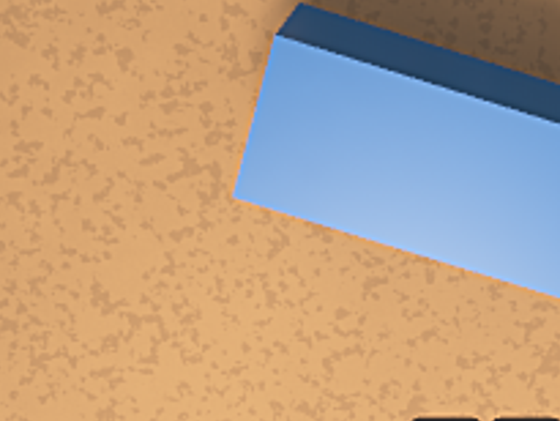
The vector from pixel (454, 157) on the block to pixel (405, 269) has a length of 3.8 centimetres.
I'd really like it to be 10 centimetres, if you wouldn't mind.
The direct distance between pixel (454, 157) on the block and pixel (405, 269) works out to 3.8 centimetres.
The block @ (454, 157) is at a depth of 19.4 centimetres.
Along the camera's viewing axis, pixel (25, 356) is 24.7 centimetres out.
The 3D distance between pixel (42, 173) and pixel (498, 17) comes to 8.5 centimetres.
